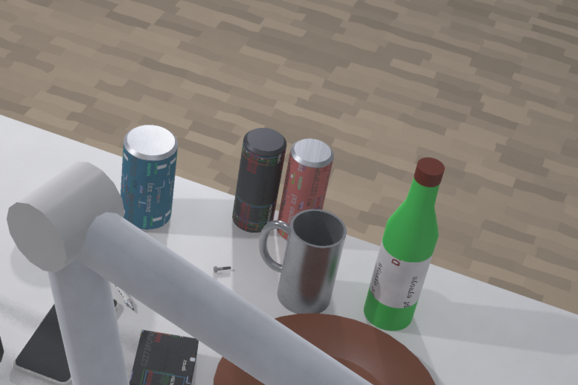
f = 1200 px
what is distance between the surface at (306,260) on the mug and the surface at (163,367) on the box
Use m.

Roughly 0.21 meters

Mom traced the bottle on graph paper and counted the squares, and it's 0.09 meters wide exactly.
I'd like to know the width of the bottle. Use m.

0.09 meters

